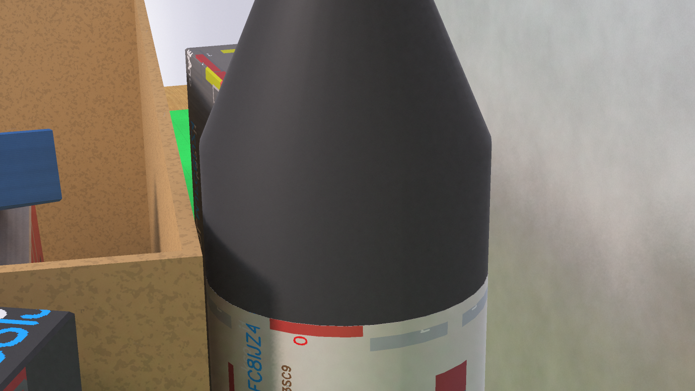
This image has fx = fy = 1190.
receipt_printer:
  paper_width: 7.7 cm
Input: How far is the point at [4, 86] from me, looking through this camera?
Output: 64.5 cm
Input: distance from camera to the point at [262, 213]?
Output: 28.2 cm
